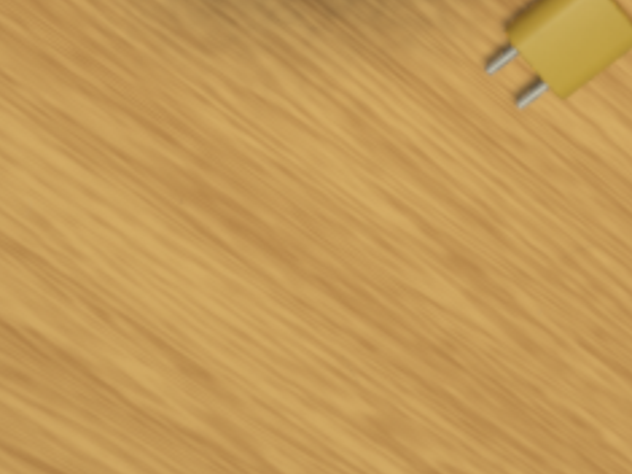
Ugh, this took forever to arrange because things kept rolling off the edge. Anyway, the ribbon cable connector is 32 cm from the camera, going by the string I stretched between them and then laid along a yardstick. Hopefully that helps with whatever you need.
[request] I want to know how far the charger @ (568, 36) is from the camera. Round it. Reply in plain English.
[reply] I'd say 40 cm.
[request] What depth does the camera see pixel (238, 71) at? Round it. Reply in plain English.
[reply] Pixel (238, 71) sits about 44 cm away.
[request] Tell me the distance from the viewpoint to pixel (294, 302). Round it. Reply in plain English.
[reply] Roughly 49 cm from the viewpoint.
